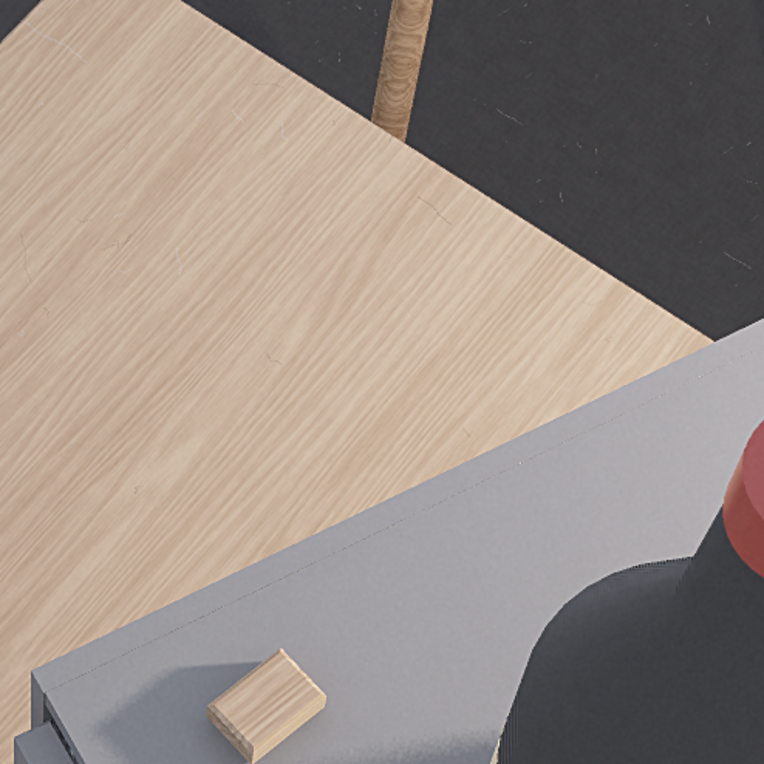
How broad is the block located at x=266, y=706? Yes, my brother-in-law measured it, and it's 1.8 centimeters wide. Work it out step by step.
Actual size = 1.8 cm (given)
No estimate is needed, so the answer is 1.8 cm.
